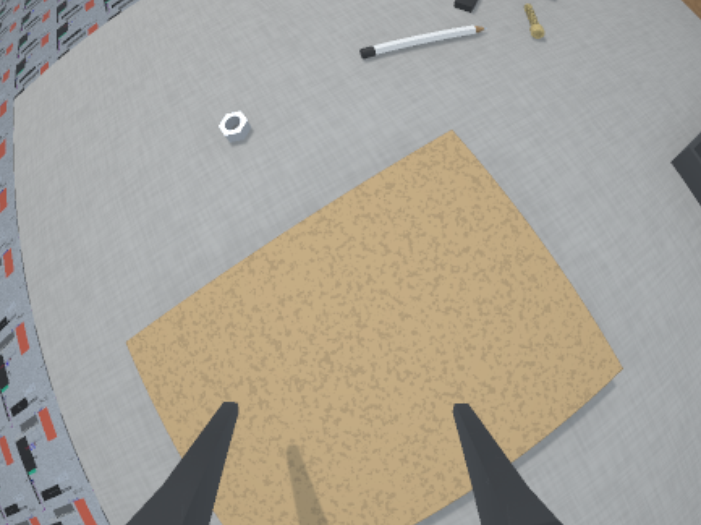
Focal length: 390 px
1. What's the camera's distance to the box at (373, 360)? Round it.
20cm
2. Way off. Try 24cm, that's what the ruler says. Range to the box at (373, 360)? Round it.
24cm
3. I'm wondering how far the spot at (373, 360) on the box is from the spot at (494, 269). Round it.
10cm
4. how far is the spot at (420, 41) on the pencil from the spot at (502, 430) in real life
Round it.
33cm
